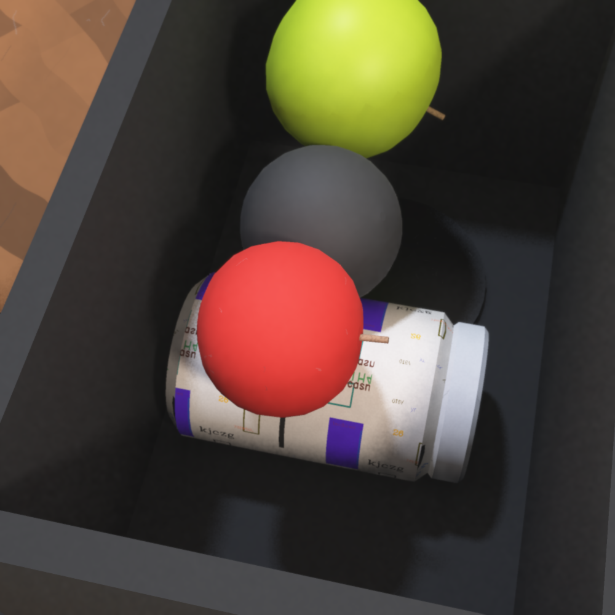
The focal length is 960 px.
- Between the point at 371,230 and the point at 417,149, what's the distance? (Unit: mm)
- The distance is about 164 mm.
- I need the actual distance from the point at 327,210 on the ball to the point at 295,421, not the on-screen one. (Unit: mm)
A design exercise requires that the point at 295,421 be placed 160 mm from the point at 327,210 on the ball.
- I get 90 mm.
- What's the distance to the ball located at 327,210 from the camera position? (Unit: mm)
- The camera is 361 mm from the ball located at 327,210.
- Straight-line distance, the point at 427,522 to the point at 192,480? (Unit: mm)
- Roughly 109 mm.
